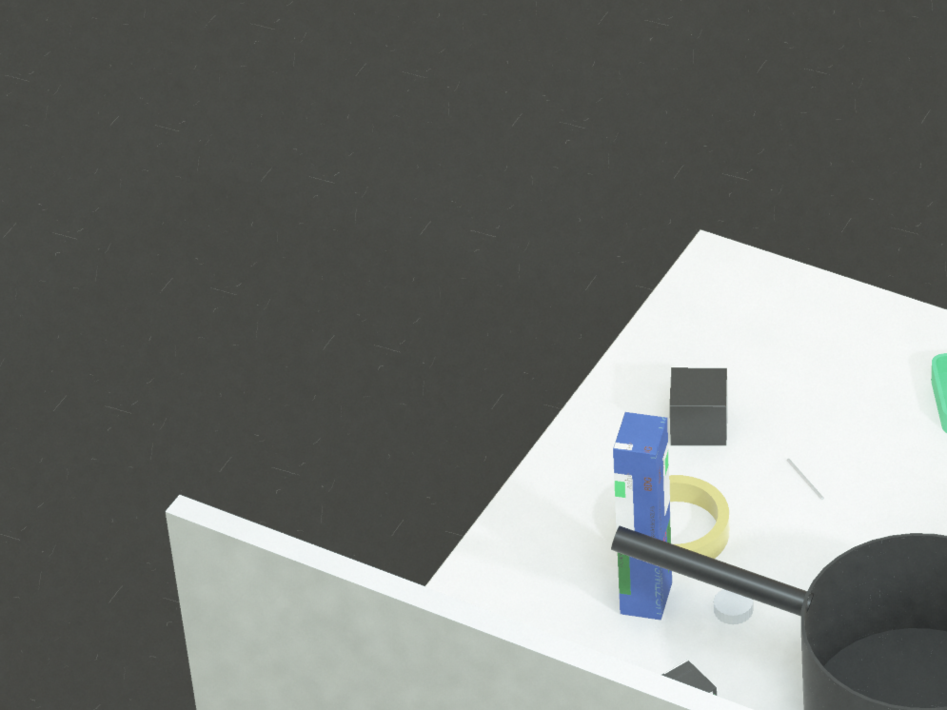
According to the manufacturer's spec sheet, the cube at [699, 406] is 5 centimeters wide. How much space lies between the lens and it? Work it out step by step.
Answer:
Real span = 5.0 cm, as given
Edges: (669, 406), (727, 406)
Apparent span = 727 - 669 = 58 px
Focal length ≈ 3880 px
Depth = focal length × real span / apparent span = 3880 × 5.0 / 58 = 334.5 cm
